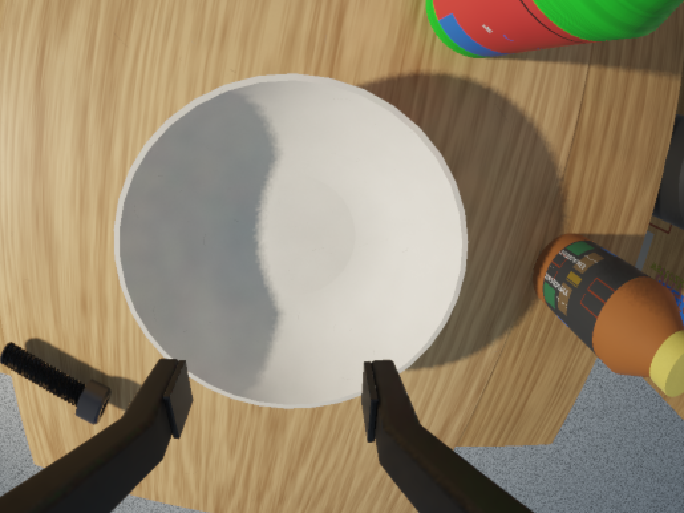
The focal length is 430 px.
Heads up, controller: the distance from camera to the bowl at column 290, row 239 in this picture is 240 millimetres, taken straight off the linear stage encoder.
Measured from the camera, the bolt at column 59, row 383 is 247 millimetres away.
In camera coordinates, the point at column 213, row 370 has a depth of 229 millimetres.
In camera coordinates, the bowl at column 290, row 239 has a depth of 240 millimetres.
